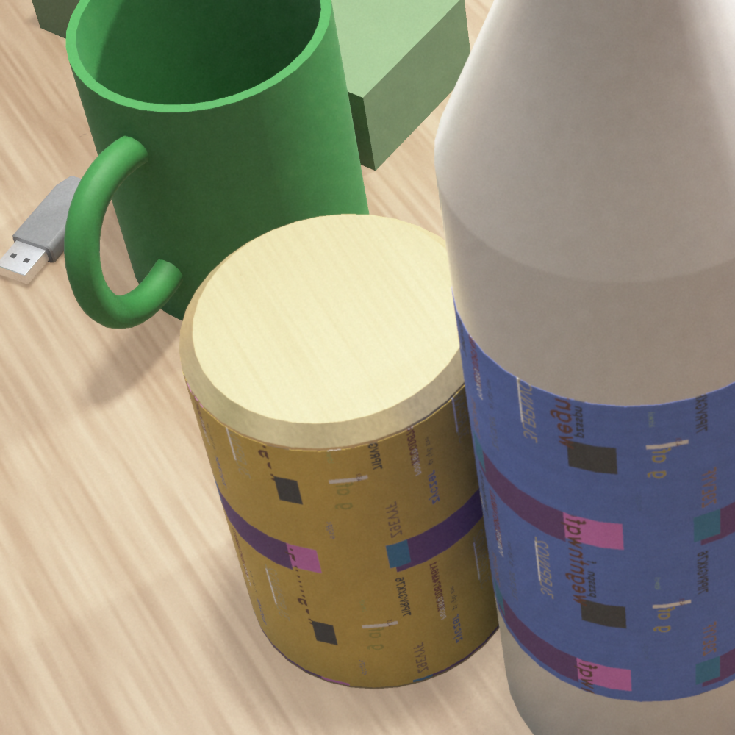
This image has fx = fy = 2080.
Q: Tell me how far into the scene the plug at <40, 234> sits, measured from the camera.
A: 667mm
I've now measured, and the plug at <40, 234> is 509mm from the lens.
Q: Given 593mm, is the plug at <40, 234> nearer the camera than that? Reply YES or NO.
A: YES
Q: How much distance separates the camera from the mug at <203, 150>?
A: 445mm
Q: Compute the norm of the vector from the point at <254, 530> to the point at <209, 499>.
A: 71mm
